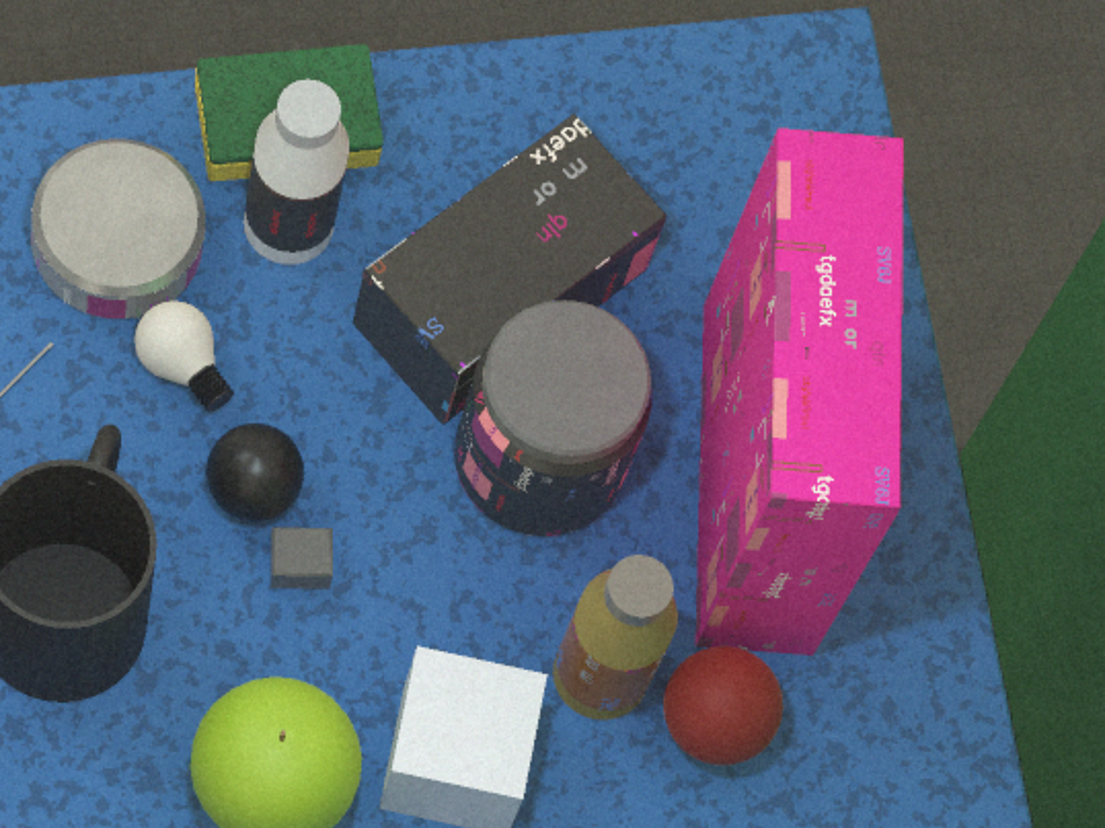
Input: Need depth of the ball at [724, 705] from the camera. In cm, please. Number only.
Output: 200
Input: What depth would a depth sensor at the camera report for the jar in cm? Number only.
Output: 198
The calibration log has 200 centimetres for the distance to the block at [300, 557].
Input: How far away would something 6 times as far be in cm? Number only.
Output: 1200
